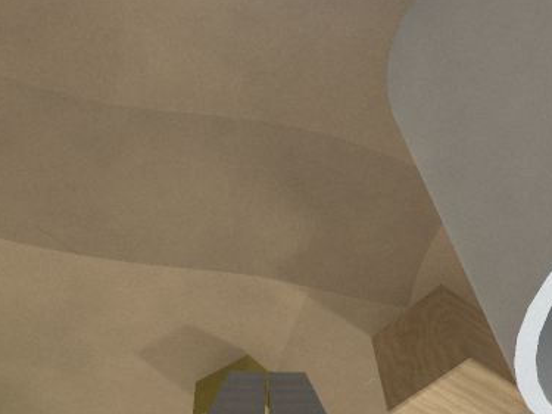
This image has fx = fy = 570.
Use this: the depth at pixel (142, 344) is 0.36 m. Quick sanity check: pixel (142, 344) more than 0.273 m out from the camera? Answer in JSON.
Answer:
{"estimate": true}
